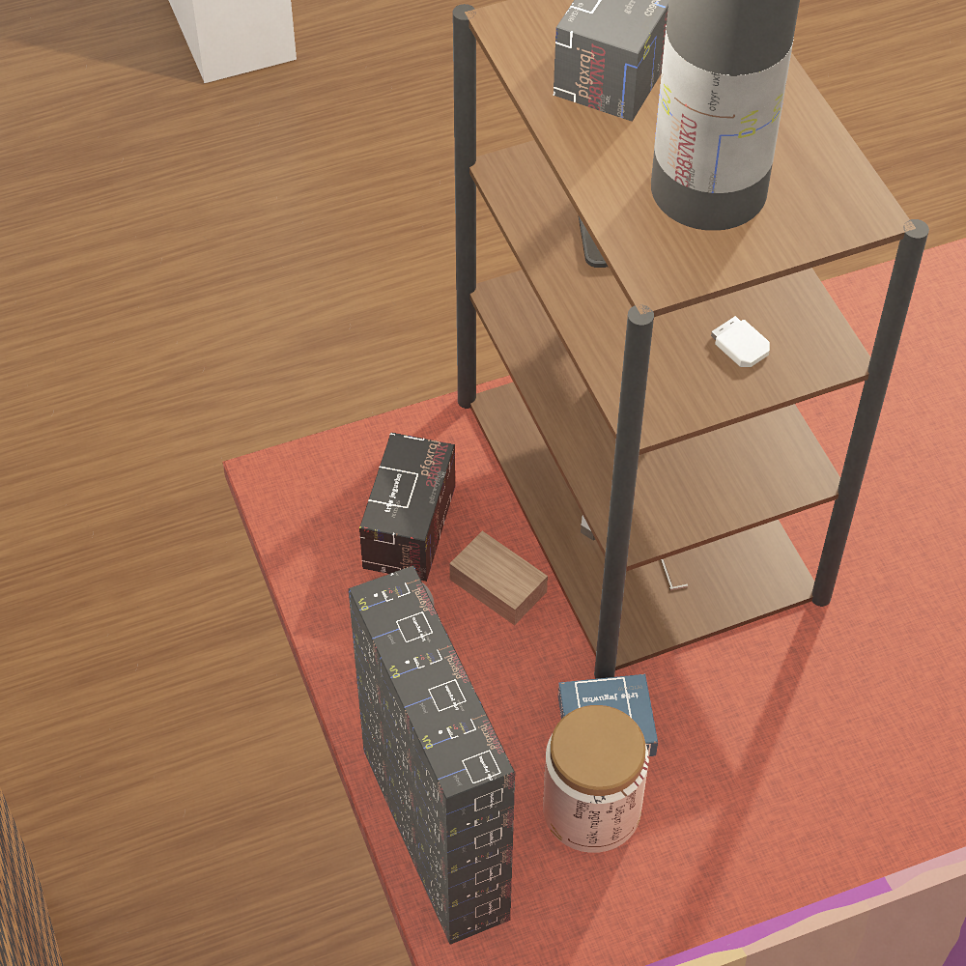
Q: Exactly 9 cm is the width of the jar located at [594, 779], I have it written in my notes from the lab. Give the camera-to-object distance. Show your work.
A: Physical span = 9.0 cm (from the question)
Endpoints: (545, 773), (644, 784)
Apparent span = √((644 - 545)² + (784 - 773)²) = 100 px
Focal length ≈ 2040 px
Depth = focal length · physical span / apparent span = 2040 · 9.0 / 100 = 183.6 cm
